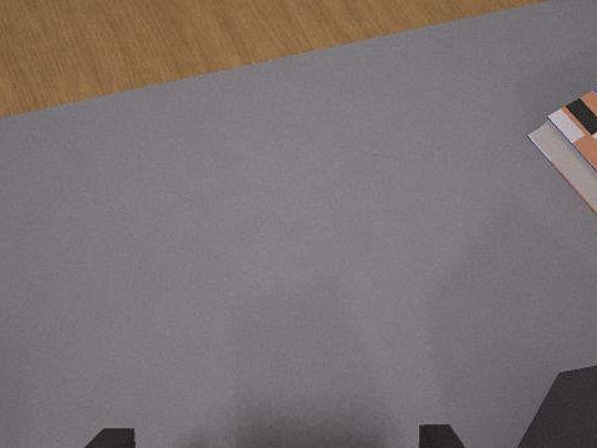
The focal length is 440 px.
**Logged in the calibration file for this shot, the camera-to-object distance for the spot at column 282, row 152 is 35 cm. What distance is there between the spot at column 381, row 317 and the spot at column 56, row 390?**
19.9 cm

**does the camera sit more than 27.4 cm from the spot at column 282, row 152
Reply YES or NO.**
YES

